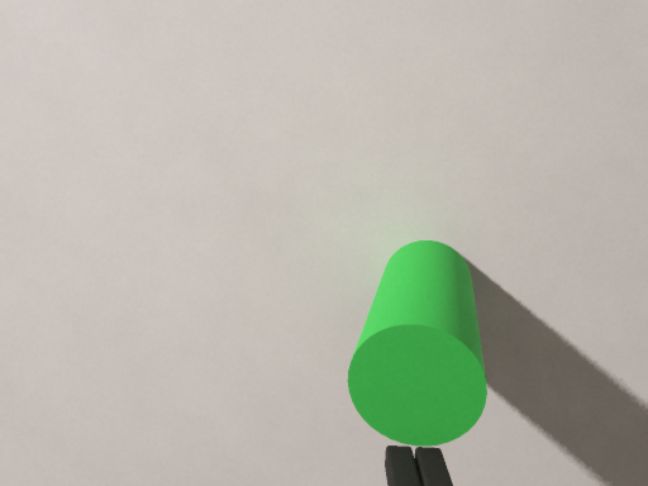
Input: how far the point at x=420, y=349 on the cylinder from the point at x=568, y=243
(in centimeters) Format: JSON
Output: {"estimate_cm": 9.7}
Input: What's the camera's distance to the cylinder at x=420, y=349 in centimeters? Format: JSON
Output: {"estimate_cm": 12.7}
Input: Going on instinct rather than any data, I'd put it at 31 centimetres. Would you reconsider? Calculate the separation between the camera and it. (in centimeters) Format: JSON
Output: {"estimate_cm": 12.7}
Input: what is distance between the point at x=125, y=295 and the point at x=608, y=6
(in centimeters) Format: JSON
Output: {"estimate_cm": 23.7}
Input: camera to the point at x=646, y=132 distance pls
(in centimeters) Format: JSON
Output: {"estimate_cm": 17.3}
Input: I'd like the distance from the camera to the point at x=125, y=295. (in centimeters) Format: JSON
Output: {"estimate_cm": 24.5}
